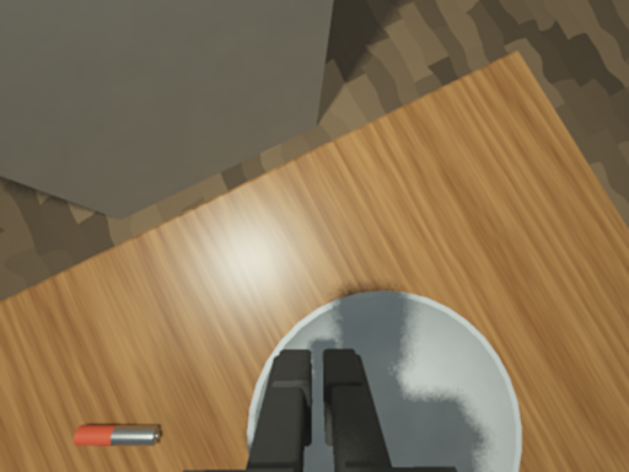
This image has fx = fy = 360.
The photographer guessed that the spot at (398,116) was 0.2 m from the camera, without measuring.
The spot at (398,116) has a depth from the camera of 0.25 m.
